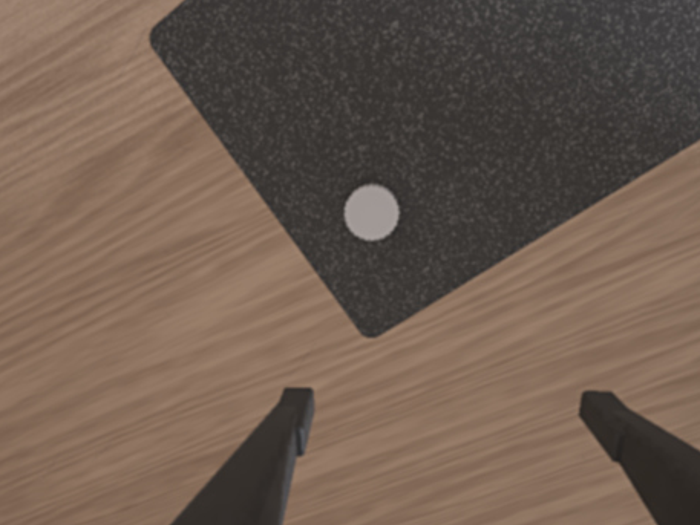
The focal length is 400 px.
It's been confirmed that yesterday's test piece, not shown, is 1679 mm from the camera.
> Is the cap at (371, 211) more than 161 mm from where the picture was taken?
yep
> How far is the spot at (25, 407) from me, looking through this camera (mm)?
It's 272 mm away.
